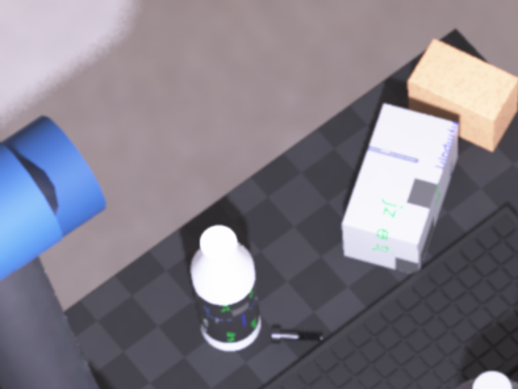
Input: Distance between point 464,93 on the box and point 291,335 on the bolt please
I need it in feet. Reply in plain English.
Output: Roughly 0.9 feet in a straight line.
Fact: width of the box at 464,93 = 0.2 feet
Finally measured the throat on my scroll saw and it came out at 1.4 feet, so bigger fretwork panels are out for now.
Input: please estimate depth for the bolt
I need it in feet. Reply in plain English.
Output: 9 feet from the camera.
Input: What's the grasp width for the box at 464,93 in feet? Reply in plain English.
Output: The stated value is 0.2 feet.
